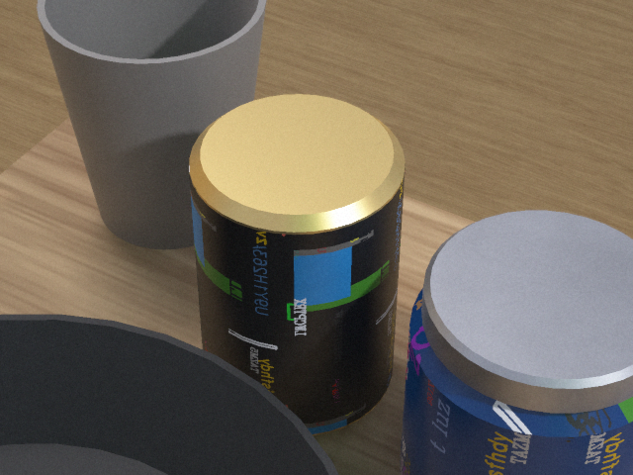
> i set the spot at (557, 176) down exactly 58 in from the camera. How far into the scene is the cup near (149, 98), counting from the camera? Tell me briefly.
That's 18 in.
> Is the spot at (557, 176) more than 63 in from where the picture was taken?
No.
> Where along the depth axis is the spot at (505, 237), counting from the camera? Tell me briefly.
16 in from the camera.
